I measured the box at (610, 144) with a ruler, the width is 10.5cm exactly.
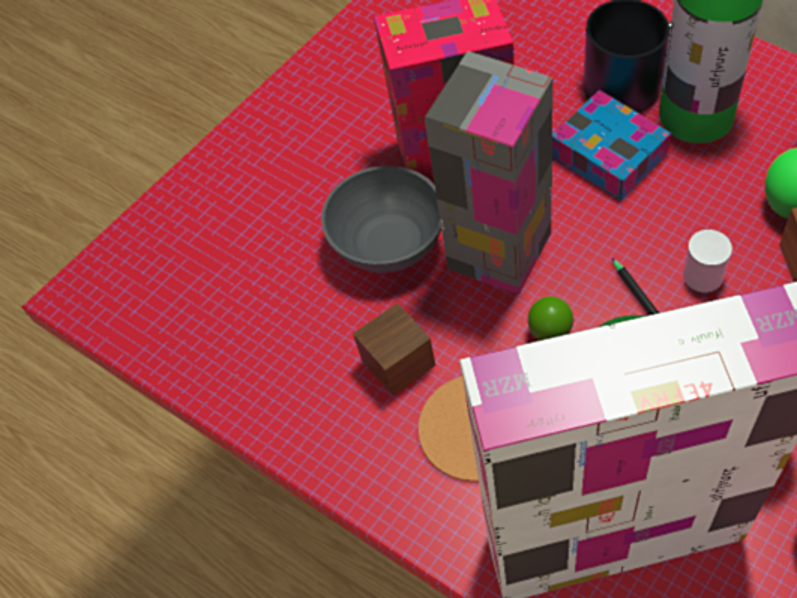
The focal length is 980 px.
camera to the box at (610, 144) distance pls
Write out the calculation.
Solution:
Physical size = 10.5 cm, as given
Edges: (569, 118), (650, 169)
Size in pixels = sqrt((650 - 569)^2 + (169 - 118)^2) = 96 px
Depth = focal length * physical size / size in pixels = 980 * 10.5 / 96 = 107.2 cm
